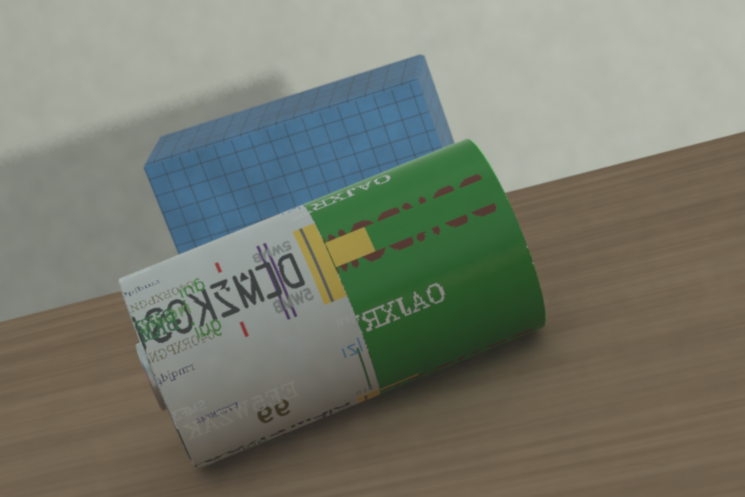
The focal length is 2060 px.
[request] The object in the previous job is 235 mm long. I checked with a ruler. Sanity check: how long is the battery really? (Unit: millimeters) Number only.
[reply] 62
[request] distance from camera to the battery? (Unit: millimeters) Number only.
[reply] 316
